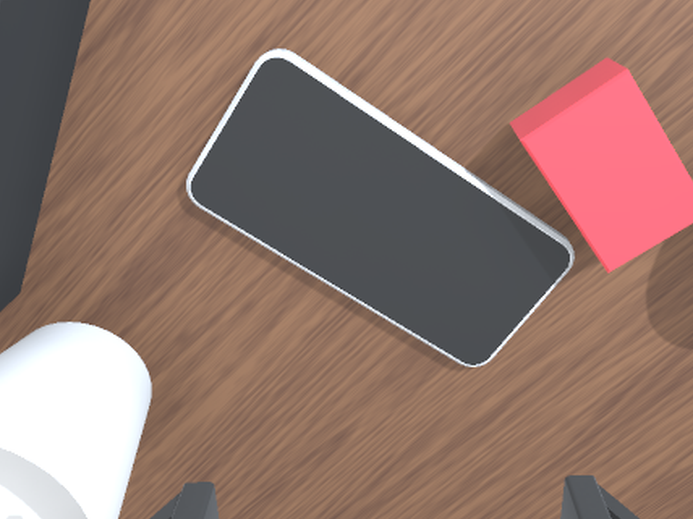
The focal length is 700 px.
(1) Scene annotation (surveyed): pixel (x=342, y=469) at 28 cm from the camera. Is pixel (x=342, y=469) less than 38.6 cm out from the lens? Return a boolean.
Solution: True
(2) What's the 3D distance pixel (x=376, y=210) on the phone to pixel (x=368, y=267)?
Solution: Straight line: 2.1 cm.
